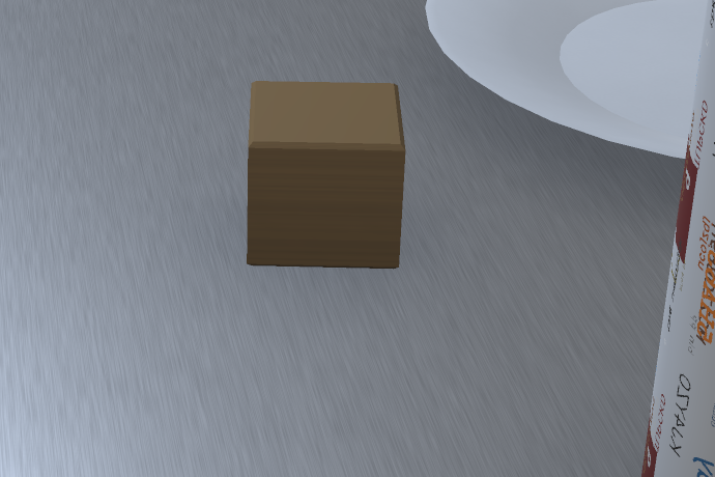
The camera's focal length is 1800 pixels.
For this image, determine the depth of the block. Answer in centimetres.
Roughly 44.5 centimeters.

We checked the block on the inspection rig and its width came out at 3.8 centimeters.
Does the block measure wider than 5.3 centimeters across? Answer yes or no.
no

